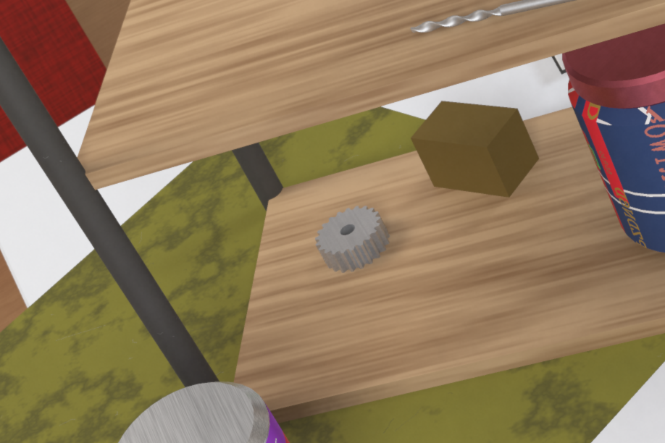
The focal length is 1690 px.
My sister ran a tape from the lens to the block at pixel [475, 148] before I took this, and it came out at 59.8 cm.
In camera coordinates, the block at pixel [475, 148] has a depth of 59.8 cm.
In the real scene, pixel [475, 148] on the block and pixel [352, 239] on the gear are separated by 5.6 cm, point to point.
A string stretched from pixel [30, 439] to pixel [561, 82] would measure 24.5 cm.
